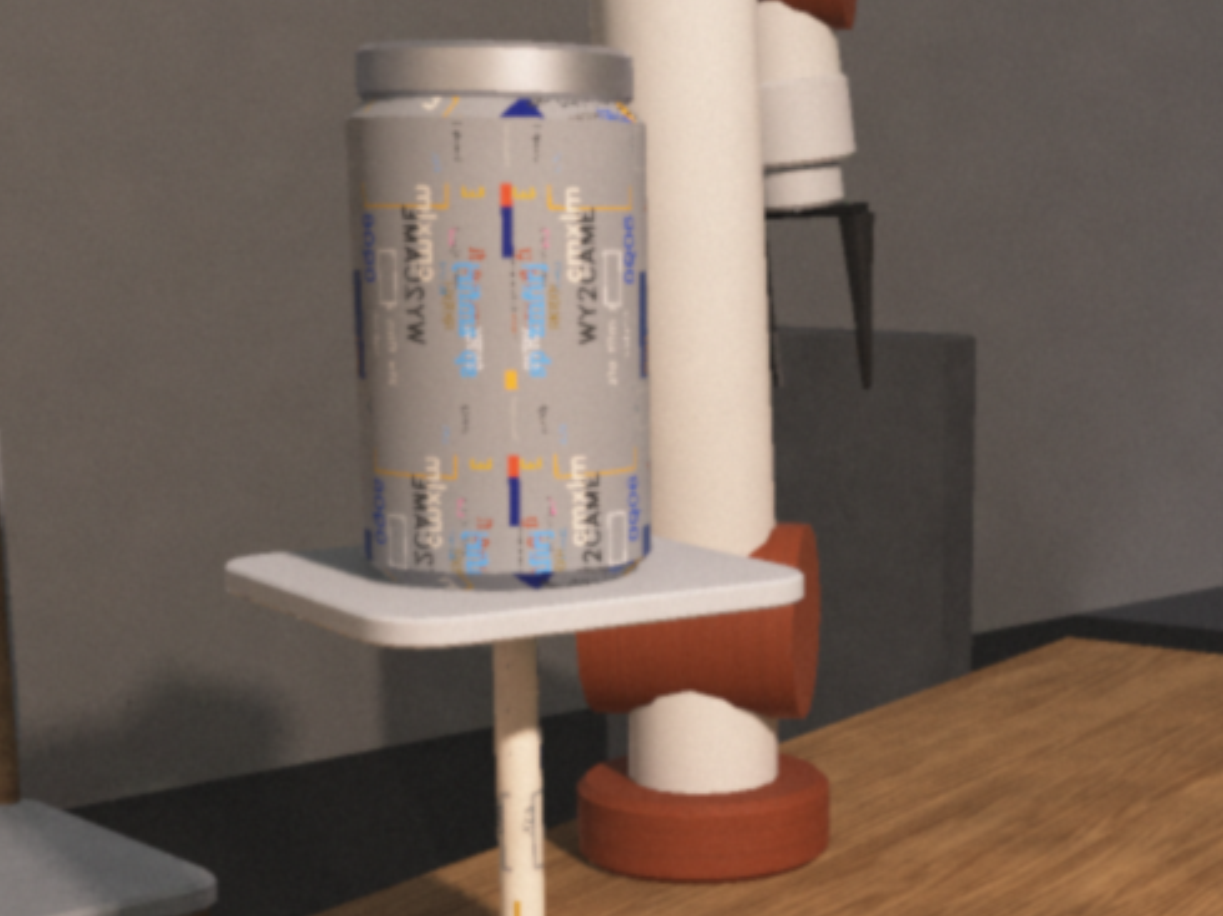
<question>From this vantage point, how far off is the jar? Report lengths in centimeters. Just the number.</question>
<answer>60.6</answer>
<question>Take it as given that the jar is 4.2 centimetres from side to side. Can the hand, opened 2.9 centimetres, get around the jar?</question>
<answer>No.</answer>
